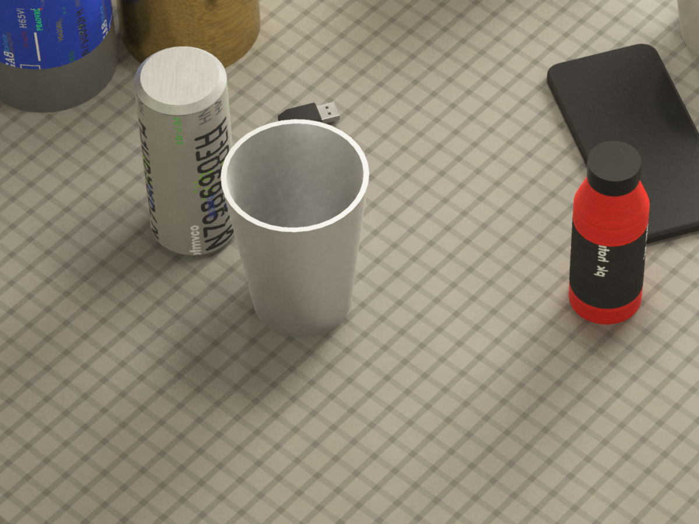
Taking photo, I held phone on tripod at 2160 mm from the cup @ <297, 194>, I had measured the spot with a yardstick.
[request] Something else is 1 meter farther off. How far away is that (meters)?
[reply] 3.16 meters
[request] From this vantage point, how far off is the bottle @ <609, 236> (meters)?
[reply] 2.09 meters
